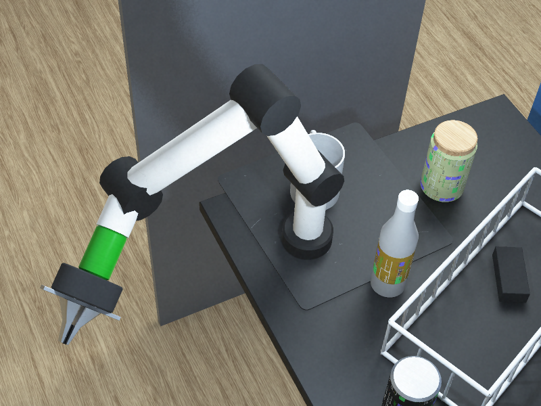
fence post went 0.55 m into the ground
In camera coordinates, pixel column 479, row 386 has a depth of 1.33 m.
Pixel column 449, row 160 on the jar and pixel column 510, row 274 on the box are 0.22 m apart.
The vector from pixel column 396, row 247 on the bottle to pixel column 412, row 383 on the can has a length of 0.22 m.
